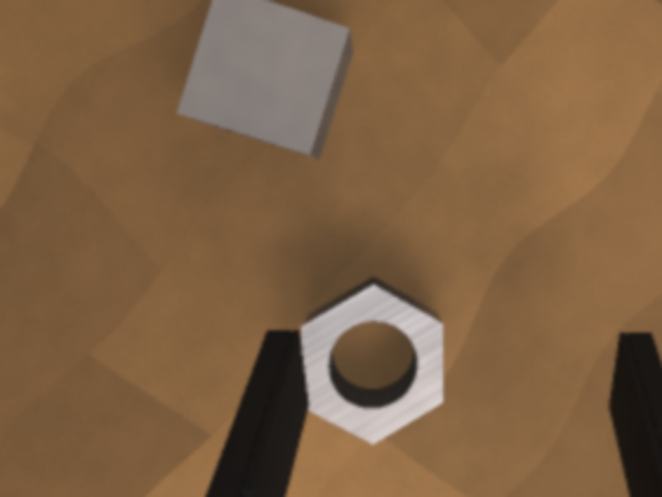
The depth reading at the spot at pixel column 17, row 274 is 0.192 m.
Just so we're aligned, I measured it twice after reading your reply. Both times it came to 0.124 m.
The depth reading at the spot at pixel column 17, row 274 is 0.124 m.
